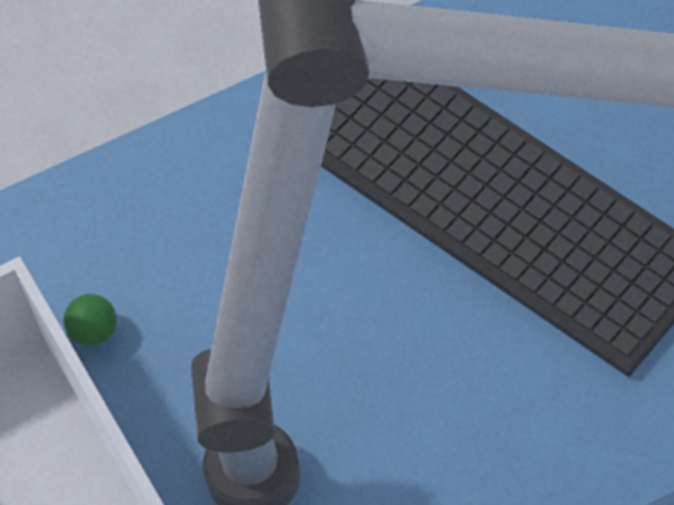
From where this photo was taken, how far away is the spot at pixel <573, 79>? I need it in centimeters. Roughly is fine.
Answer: 126 cm
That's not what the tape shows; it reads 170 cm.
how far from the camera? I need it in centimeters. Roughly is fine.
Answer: 170 cm
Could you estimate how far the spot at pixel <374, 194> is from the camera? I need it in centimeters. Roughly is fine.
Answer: 252 cm
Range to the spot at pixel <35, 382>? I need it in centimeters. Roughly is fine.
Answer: 245 cm
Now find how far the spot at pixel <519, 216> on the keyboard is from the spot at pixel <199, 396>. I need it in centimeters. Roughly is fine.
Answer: 49 cm
